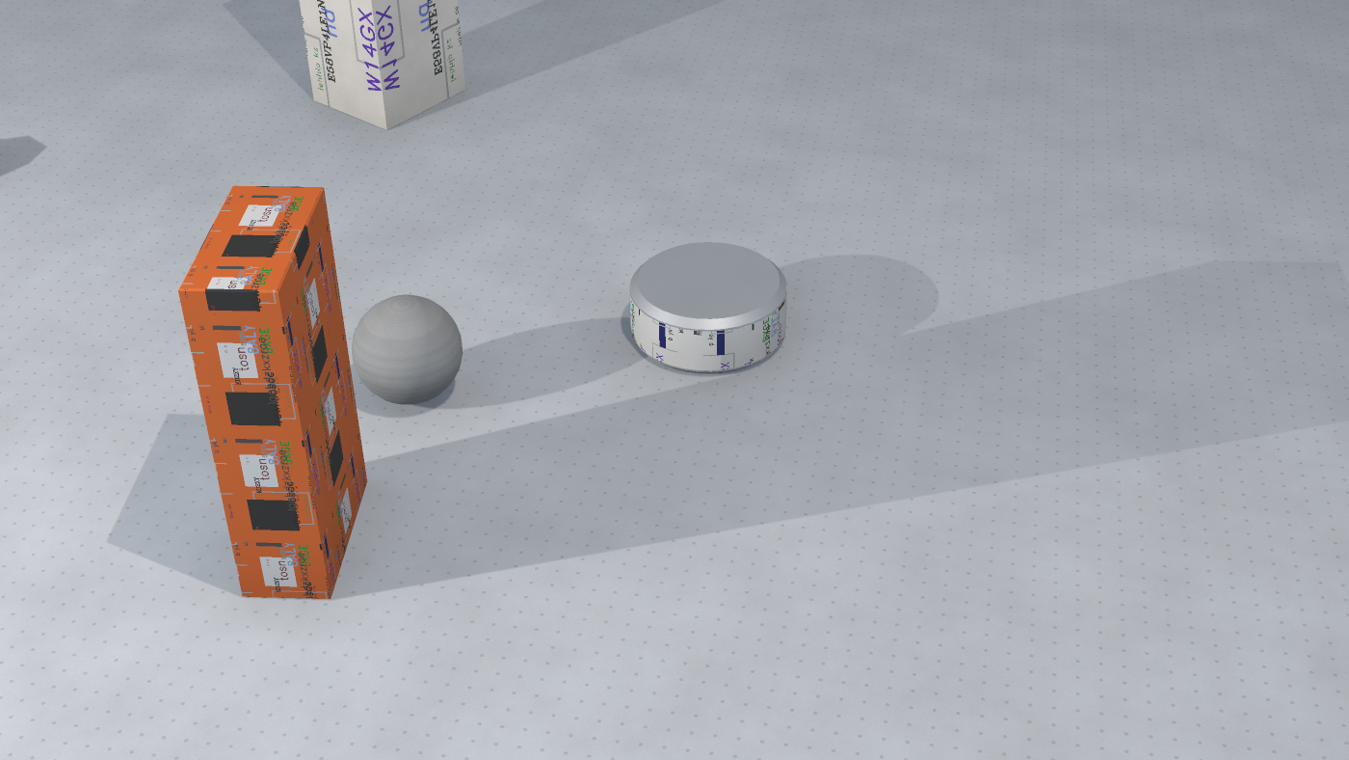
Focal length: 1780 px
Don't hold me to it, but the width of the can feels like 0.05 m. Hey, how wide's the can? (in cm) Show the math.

Distance ≈ 94.2 cm
Endpoints: (630, 308), (785, 308)
Apparent span = 785 - 630 = 155 px
Physical span = distance * apparent span / focal length = 94.2 * 155 / 1780 = 8.2 cm
